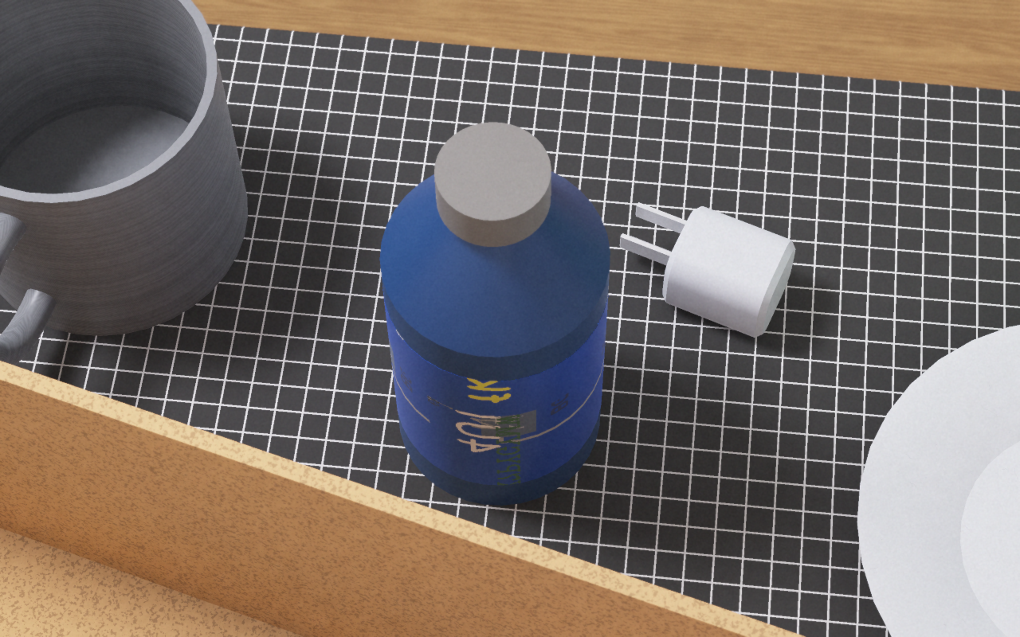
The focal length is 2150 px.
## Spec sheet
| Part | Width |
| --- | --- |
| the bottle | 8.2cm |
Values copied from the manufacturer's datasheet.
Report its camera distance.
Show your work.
Real size ≈ 8.2 cm (from the question)
Opposite edges: (384, 308), (607, 319)
Size in pixels = √((607 - 384)² + (319 - 308)²) = 223 px
Distance = focal length · real size / size in pixels = 2150 · 8.2 / 223 = 79.1 cm
